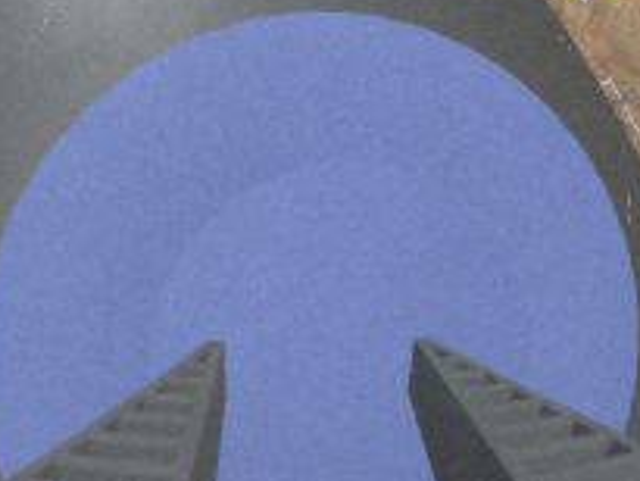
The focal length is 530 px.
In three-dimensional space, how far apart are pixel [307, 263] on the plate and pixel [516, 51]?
about 145 millimetres
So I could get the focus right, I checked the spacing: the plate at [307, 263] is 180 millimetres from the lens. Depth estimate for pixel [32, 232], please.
about 146 millimetres
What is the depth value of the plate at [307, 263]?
180 millimetres
